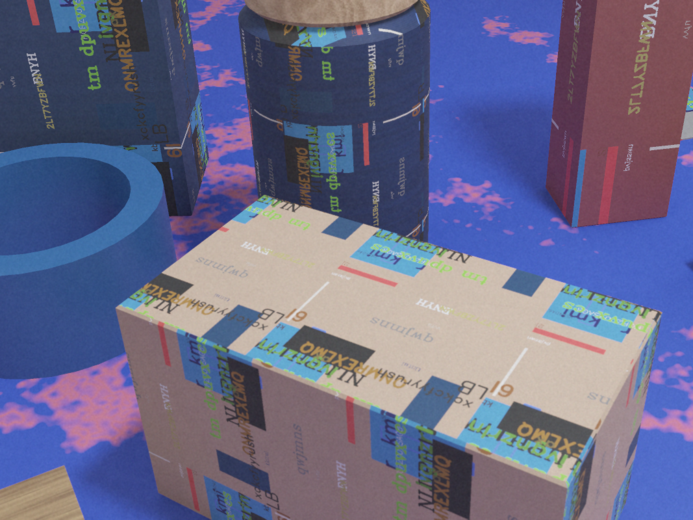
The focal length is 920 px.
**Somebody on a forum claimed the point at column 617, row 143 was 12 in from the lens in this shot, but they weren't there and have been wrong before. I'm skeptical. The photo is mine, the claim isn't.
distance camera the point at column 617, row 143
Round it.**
approximately 16 in

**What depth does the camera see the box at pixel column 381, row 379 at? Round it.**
approximately 9 in

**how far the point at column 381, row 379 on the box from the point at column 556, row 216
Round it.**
approximately 9 in

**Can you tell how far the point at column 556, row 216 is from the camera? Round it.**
approximately 17 in

